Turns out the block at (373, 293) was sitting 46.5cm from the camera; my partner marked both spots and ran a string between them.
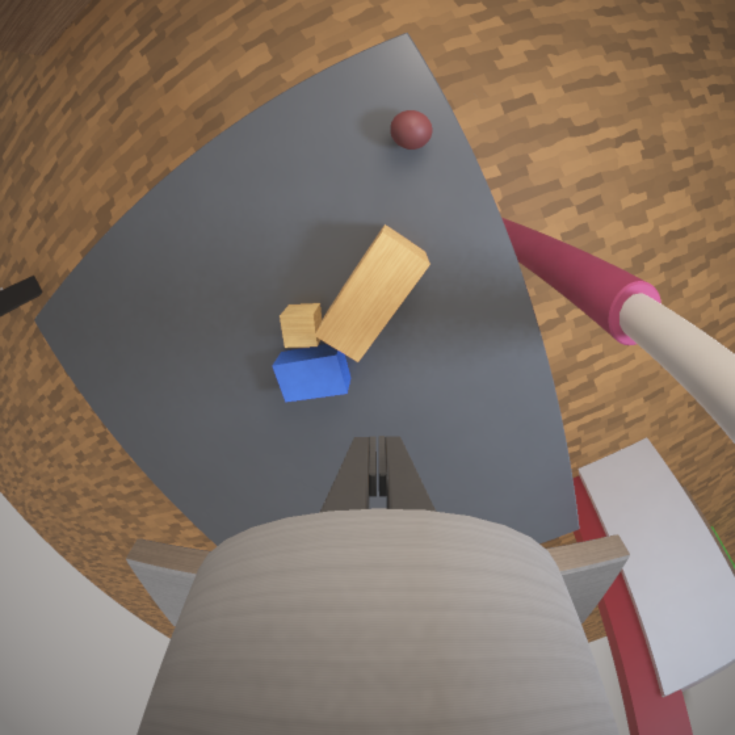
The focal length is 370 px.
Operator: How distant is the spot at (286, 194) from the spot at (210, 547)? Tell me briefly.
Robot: Straight line: 305.5cm.
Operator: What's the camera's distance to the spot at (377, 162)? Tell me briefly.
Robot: Depth: 46.2cm.
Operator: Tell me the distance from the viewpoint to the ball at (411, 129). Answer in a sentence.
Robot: That's 39.1cm.
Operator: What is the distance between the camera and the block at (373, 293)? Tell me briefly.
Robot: 46.5cm from the camera.
